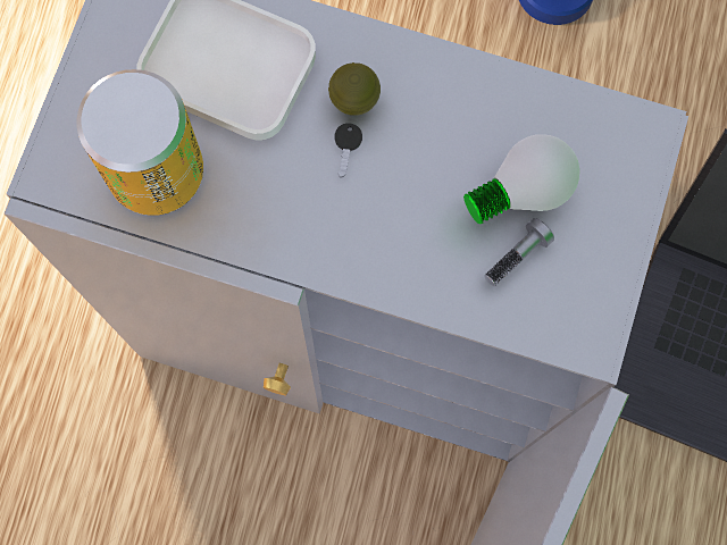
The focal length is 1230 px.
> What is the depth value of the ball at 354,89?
Around 912 millimeters.
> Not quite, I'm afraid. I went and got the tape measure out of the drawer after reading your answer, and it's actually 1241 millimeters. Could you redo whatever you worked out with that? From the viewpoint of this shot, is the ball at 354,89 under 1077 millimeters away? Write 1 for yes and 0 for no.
0
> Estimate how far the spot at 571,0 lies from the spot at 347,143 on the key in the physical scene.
It comes to 1051 millimeters.
